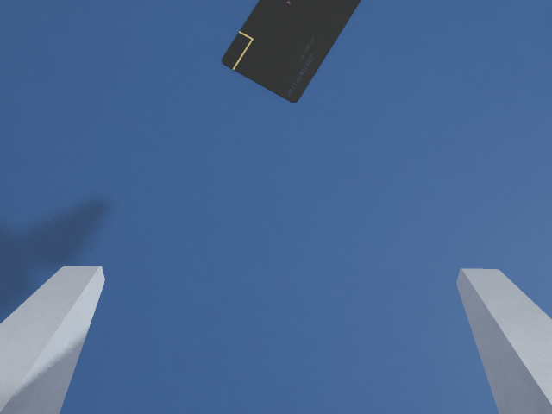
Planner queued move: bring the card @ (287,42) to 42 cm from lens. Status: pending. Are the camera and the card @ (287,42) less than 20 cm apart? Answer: Nope
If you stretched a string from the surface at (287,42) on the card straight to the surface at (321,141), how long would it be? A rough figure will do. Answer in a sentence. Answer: Measured in 3D, the distance from the surface at (287,42) on the card to the surface at (321,141) is 6 cm.
